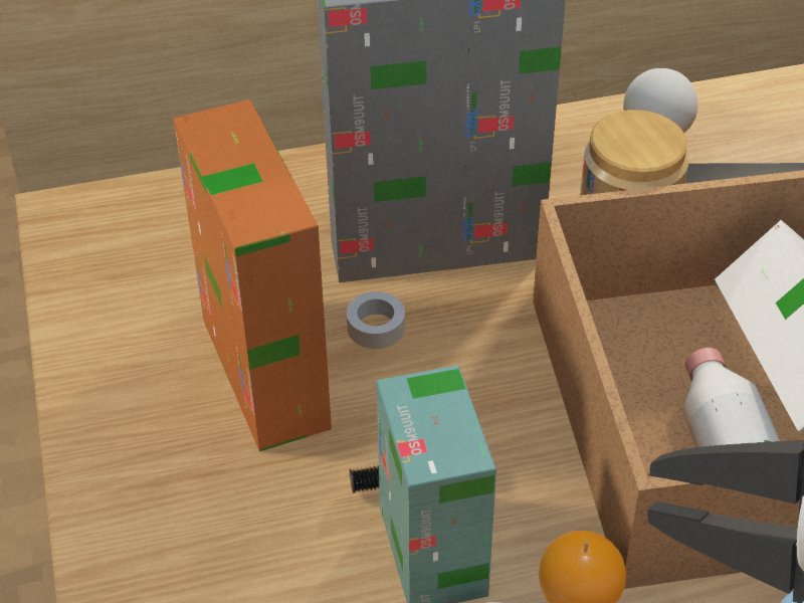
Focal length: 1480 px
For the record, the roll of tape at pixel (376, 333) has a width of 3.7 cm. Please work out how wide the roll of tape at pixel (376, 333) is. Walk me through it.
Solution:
True size: about 3.7 cm (your figure)
So the width is 3.7 cm.
